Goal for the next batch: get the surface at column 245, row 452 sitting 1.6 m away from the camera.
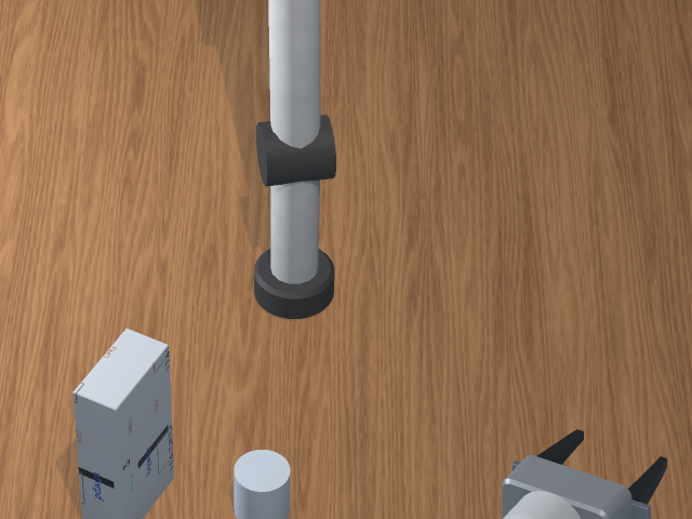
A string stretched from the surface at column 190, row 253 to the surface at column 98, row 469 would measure 0.4 m.
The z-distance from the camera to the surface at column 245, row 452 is 2.2 m.
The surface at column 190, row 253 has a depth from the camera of 2.4 m.
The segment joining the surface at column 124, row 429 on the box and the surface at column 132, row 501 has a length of 0.1 m.
